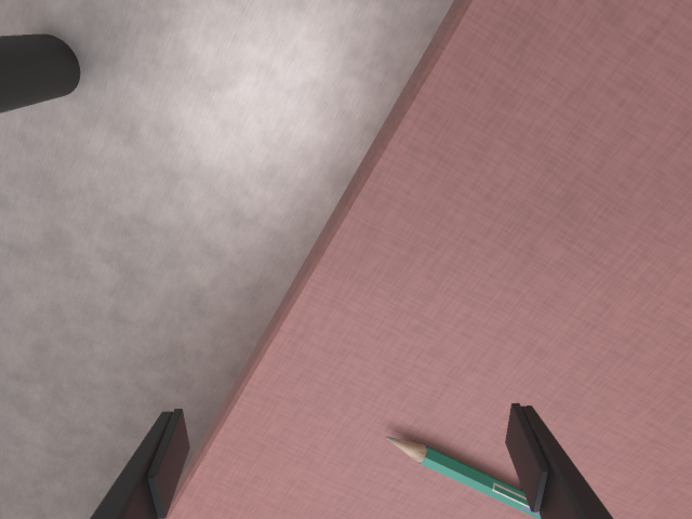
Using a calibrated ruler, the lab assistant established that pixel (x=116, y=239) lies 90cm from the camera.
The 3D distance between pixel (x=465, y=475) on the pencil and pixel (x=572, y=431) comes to 5.8cm.
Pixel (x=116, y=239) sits 90cm from the camera.
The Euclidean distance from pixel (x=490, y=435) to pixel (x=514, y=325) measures 6.5cm.
